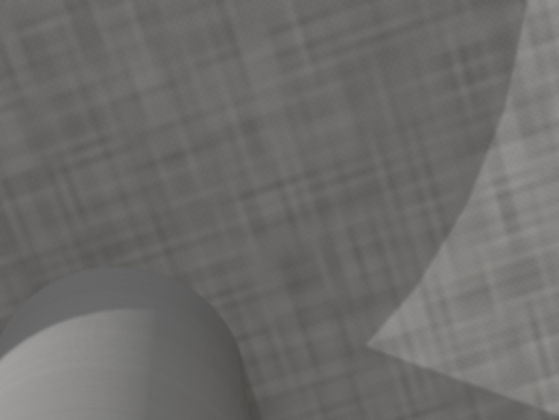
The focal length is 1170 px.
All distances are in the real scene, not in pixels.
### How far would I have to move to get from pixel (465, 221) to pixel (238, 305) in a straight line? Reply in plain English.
The distance is about 1.5 in.

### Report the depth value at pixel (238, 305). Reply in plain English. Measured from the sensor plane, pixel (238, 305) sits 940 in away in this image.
About 7.3 in, going by the photo. Is 940 in a typo?

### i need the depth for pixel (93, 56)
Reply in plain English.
It's 6.8 in away.

